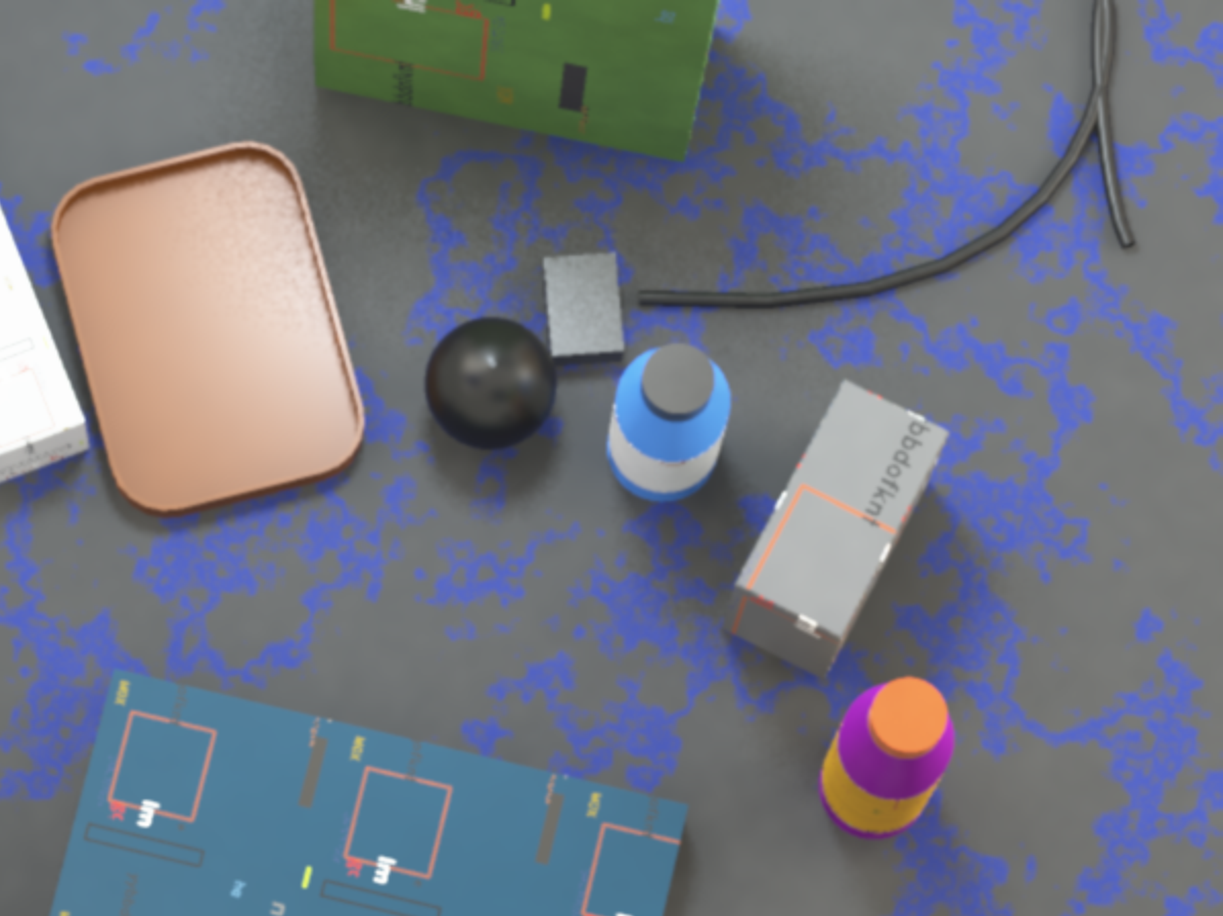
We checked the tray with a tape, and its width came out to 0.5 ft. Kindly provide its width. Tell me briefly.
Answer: The stated value is 0.5 ft.
